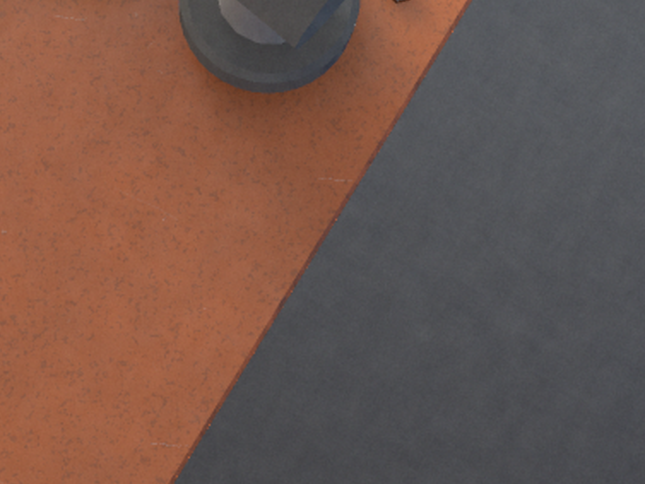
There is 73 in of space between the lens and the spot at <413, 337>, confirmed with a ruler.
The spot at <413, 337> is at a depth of 73 in.
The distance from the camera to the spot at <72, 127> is 47 in.
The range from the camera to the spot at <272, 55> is 46 in.
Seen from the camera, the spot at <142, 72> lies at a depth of 47.2 in.
